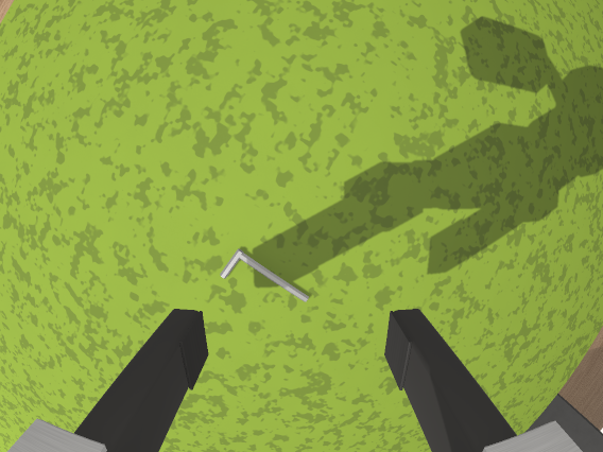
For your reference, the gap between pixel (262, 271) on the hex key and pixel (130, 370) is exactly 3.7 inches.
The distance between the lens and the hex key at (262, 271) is 6.4 inches.
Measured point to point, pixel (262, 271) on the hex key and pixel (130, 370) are 3.7 inches apart.
